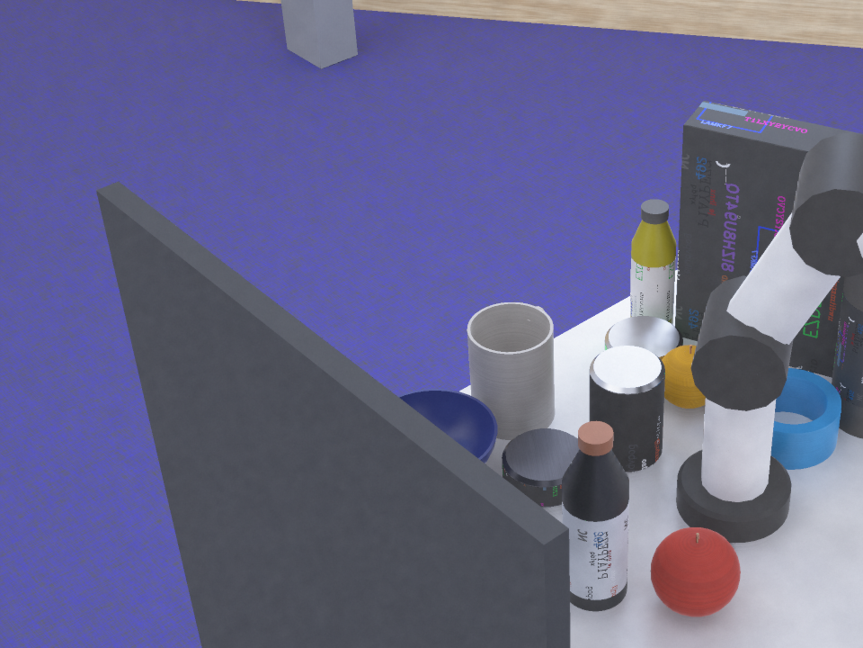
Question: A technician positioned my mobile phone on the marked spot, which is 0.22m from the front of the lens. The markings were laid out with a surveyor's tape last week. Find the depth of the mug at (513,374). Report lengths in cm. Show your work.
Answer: True size: about 14.0 cm
Edges: (510, 302), (512, 438)
Size in pixels = sqrt((512 - 510)^2 + (438 - 302)^2) = 136 px
Focal length: about 1500 px
Distance = focal length * true size / size in pixels = 1500 * 14.0 / 136 = 154.4 cm
